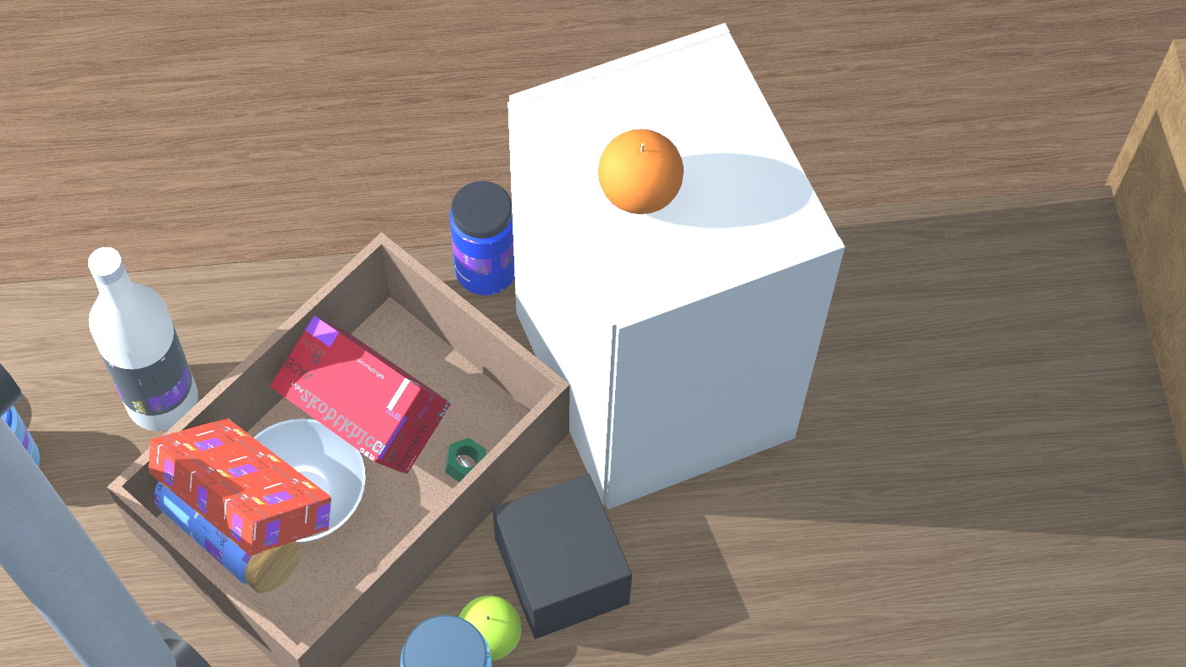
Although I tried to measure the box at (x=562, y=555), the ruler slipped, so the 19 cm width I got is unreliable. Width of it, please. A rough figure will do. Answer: 11 cm
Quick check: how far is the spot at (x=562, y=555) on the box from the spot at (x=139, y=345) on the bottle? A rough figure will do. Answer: 45 cm
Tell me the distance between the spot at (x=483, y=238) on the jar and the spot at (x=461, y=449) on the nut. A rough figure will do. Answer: 22 cm
